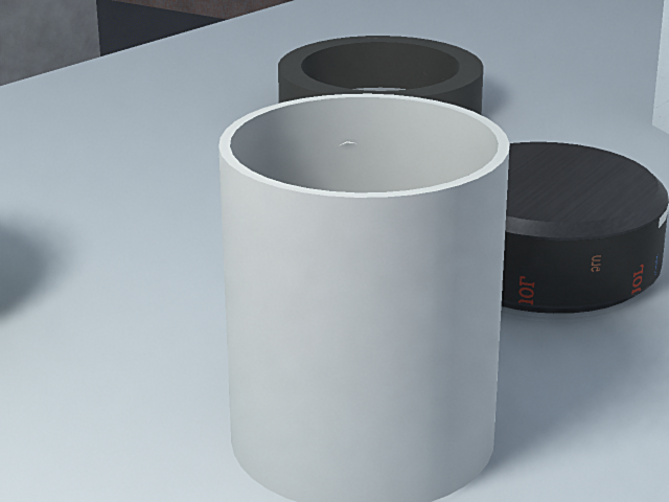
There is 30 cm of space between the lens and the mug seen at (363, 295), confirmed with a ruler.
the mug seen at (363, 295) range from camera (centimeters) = 30
